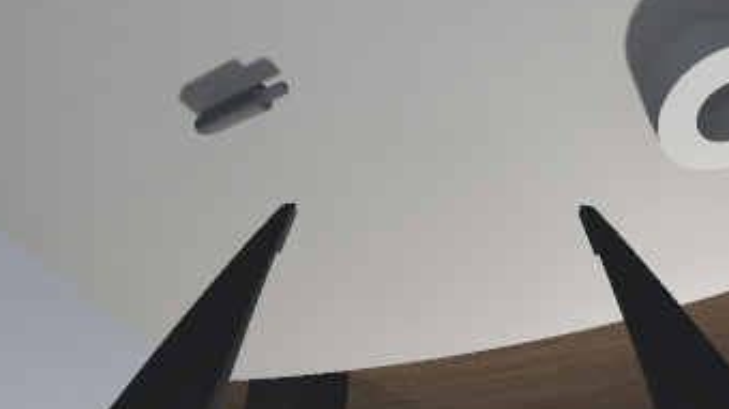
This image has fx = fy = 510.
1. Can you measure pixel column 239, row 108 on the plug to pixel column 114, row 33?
6.3 cm.
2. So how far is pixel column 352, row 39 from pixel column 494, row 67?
5.3 cm.
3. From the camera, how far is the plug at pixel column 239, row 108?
19.3 cm.
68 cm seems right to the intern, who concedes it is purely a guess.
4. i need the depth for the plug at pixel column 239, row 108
19.3 cm.
